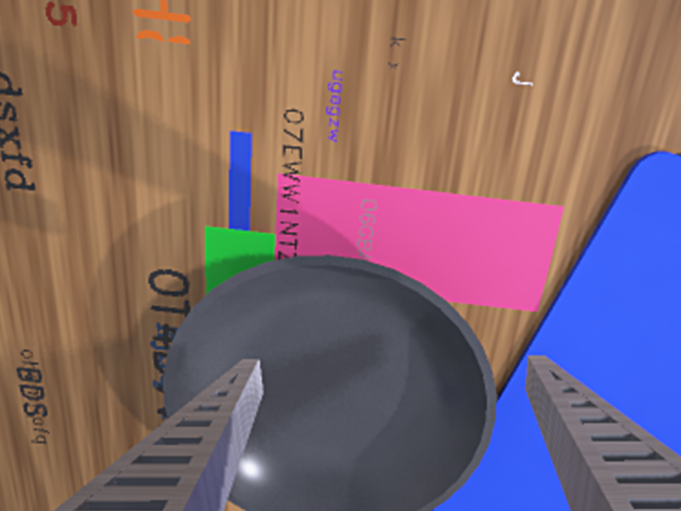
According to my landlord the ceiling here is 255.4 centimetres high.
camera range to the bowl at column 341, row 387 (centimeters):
18.5
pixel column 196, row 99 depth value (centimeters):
16.1
